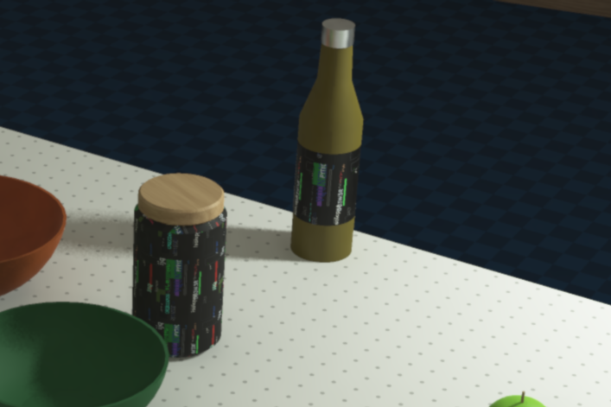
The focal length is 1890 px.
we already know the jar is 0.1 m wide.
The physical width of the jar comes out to 0.1 m.
